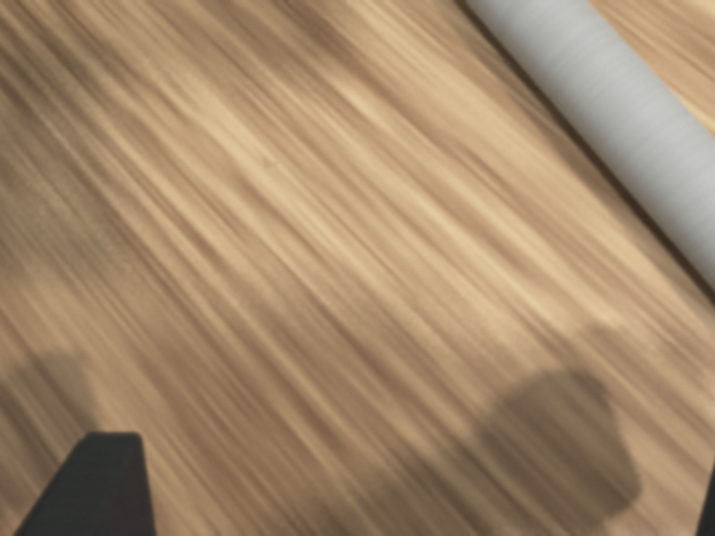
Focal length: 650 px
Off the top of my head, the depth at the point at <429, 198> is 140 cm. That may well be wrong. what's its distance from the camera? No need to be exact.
Approx. 12 cm
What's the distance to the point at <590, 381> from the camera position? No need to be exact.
Approx. 11 cm
